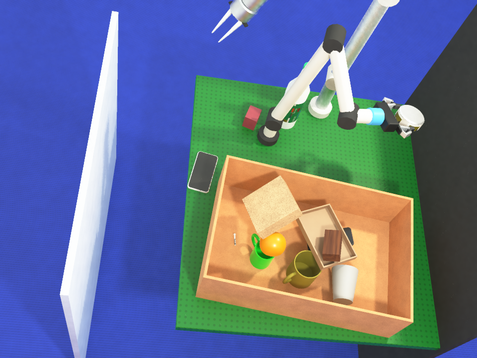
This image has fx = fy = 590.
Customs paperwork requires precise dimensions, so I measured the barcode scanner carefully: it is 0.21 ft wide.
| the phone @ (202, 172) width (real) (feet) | 0.2 |
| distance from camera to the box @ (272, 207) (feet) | 5.6 |
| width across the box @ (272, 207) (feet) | 0.5 |
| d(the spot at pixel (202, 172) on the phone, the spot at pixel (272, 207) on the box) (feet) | 1.1 |
